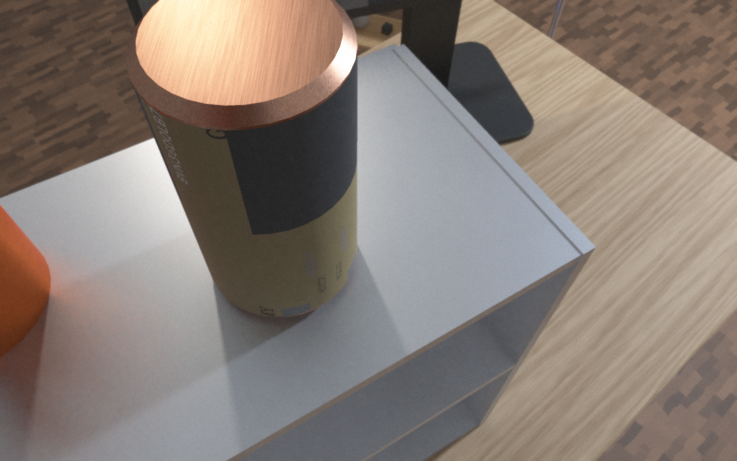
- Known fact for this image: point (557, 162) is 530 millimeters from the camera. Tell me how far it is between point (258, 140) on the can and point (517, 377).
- I get 344 millimeters.
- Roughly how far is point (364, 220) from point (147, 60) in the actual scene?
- Straight line: 110 millimeters.
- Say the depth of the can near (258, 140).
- It's 125 millimeters away.
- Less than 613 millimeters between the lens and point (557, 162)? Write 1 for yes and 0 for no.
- 1
